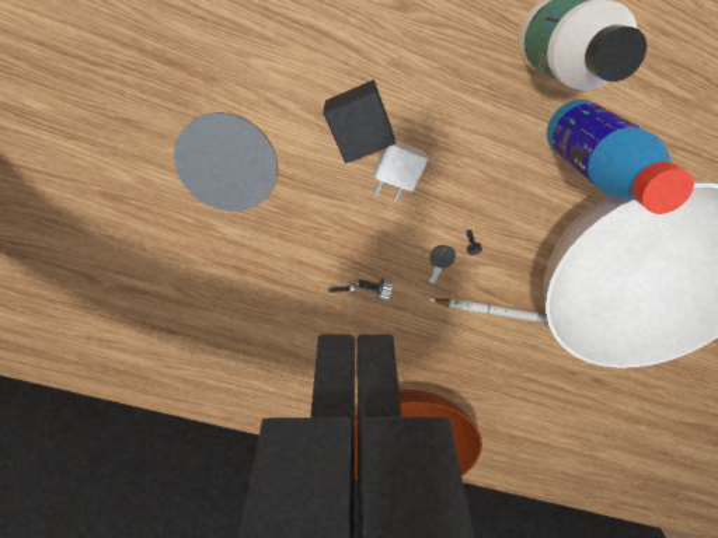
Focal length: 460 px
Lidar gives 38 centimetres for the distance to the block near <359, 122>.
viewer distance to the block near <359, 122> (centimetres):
38
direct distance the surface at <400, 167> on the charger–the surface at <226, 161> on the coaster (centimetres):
16.5
